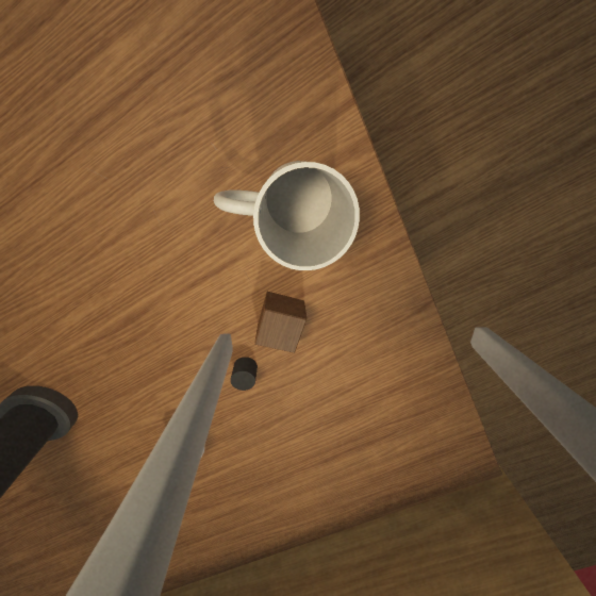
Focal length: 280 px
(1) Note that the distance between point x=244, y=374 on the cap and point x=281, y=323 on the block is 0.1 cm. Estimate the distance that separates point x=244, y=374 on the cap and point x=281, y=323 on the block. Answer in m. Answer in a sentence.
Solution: I think there's been a mix-up: it looks like 0.1m, not 0.1 cm.
